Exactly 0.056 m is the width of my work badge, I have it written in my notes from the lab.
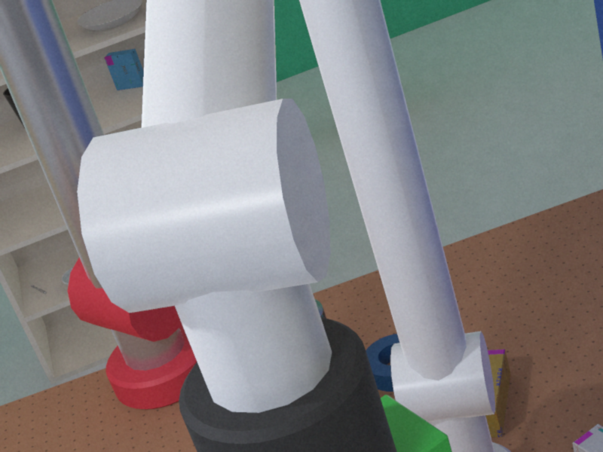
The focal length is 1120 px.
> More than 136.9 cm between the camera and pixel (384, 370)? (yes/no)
no
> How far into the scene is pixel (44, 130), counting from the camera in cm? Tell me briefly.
Around 98.9 cm.
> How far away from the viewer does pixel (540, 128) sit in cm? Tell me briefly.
332.2 cm, roughly.
